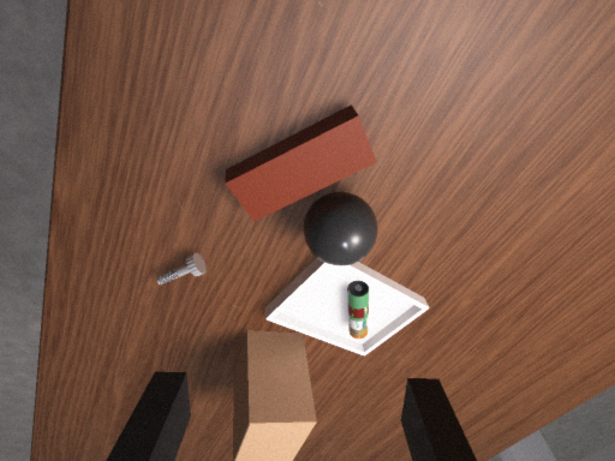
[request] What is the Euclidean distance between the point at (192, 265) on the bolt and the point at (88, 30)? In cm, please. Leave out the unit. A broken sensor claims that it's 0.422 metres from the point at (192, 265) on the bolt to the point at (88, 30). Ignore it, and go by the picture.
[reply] 17.1
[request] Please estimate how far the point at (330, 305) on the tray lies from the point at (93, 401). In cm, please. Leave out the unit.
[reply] 30.8
